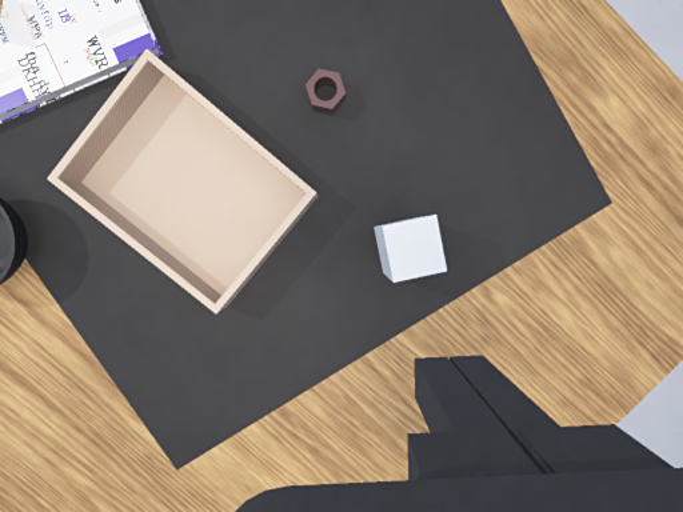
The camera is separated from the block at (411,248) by 21 cm.
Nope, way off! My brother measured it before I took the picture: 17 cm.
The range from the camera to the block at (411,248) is 17 cm.
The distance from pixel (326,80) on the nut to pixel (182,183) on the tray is 11 cm.
